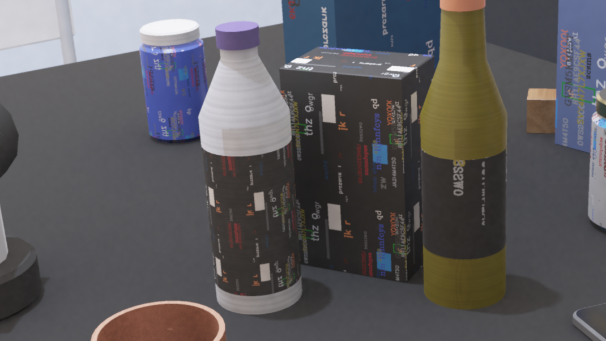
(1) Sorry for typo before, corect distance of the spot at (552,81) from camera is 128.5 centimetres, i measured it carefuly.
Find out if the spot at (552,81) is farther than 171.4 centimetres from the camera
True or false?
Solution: False.
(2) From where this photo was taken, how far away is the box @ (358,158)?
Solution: 81.2 centimetres.
